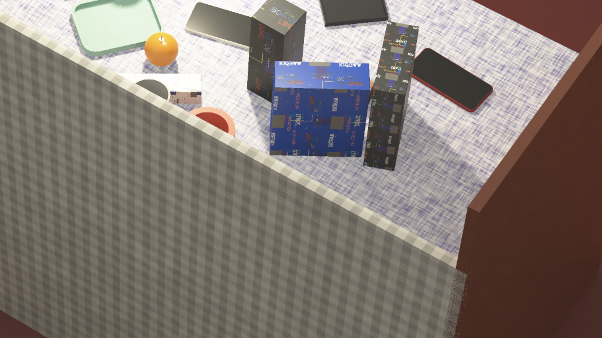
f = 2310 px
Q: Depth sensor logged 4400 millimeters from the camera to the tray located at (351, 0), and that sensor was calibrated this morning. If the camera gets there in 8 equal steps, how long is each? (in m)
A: 0.55 meters
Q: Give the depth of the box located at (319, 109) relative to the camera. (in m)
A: 4.06 meters
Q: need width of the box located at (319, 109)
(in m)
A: 0.17 meters
